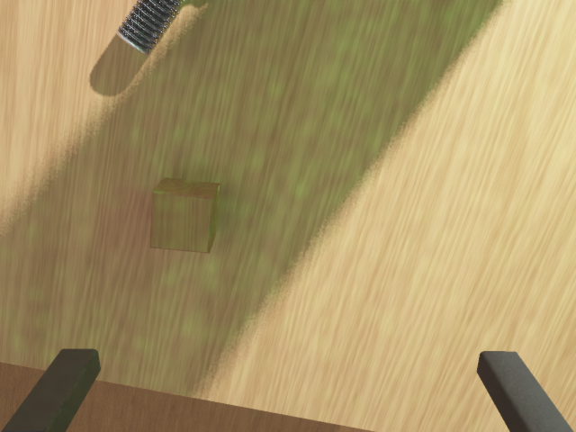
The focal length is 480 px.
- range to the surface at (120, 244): 12 inches
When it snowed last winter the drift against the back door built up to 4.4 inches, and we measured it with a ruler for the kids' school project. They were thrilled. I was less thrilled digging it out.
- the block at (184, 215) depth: 10.4 inches
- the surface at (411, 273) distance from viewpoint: 12.4 inches
